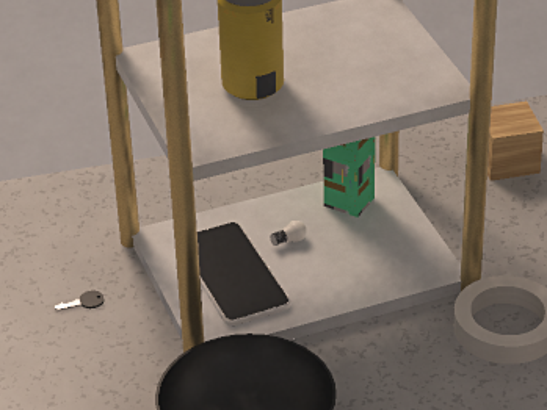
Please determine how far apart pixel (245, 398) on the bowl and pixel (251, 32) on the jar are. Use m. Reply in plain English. In the real scene, pixel (245, 398) on the bowl and pixel (251, 32) on the jar are separated by 0.36 meters, point to point.
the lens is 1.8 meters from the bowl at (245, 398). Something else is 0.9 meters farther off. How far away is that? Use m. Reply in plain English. Going by the figure you gave, it's 2.7 meters.
